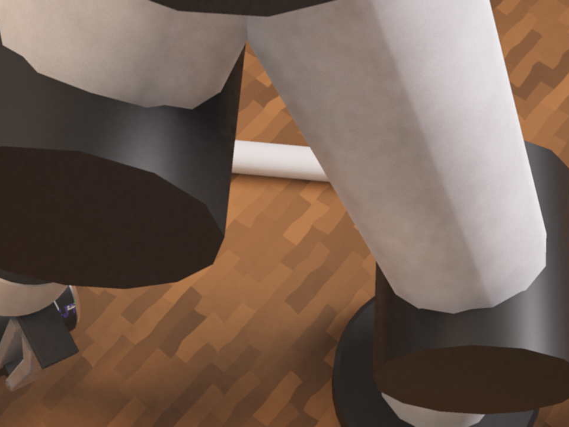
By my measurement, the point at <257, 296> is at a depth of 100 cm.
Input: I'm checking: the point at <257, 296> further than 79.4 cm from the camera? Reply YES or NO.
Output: YES.
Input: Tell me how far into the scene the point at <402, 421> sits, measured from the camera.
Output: 89.2 cm.
